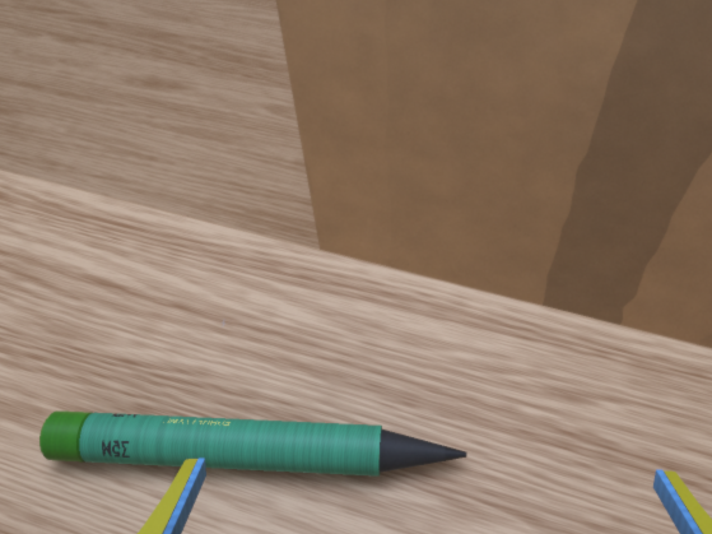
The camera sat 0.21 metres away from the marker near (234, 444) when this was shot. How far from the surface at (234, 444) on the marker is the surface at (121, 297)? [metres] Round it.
0.08 metres.
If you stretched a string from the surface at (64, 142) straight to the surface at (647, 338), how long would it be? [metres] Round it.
1.35 metres.
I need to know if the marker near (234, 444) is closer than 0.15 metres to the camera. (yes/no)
No.
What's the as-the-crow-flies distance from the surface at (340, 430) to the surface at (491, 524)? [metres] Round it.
0.05 metres.
